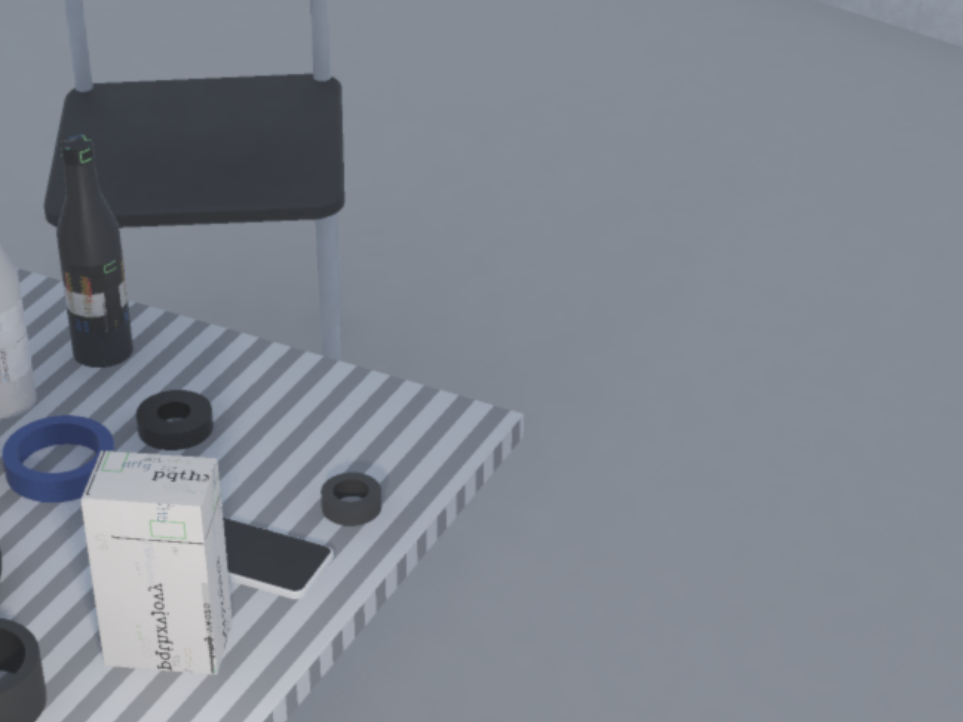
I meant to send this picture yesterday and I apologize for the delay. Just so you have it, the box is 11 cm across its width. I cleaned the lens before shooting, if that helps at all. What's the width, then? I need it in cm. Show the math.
Physical size = 11.0 cm (your figure)
Answer: 11.0 cm
